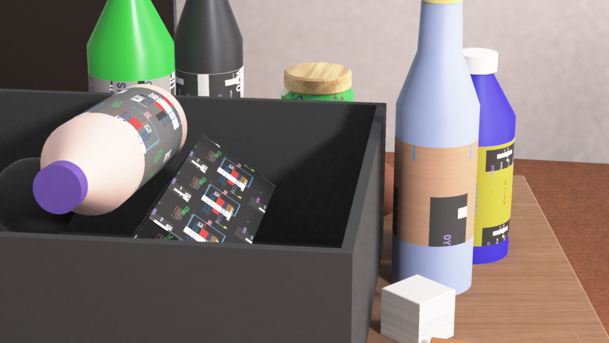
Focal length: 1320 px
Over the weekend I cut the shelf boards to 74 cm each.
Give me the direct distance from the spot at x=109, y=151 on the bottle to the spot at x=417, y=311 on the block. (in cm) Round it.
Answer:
Roughly 23 cm.
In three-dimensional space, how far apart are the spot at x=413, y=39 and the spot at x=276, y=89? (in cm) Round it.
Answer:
Looks like 45 cm.
